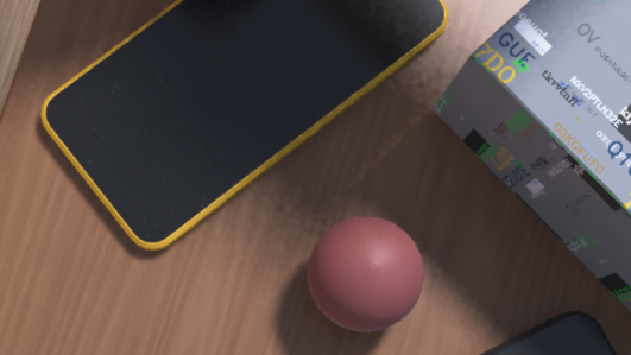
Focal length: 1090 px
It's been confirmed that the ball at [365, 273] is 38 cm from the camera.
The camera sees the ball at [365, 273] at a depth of 38 cm.
